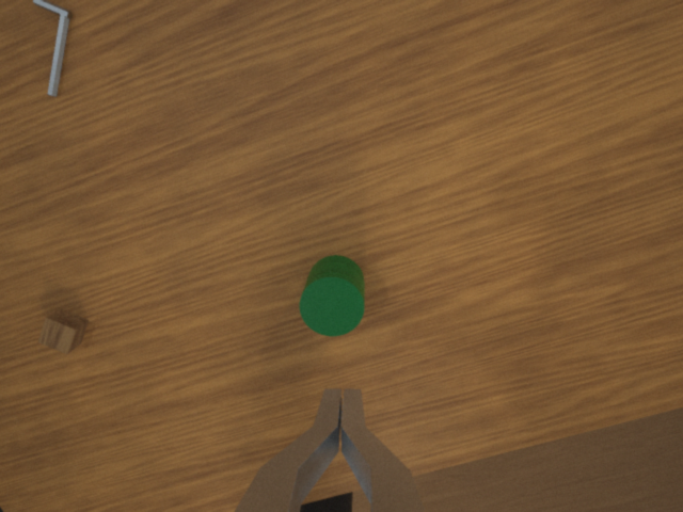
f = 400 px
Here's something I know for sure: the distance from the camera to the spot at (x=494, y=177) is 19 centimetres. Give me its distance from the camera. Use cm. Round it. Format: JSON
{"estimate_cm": 19}
